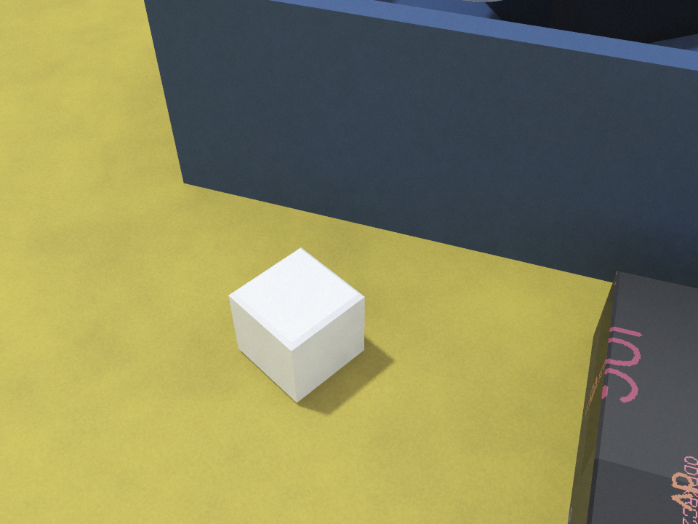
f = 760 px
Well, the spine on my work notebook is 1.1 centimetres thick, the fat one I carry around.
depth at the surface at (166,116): 29.5 centimetres
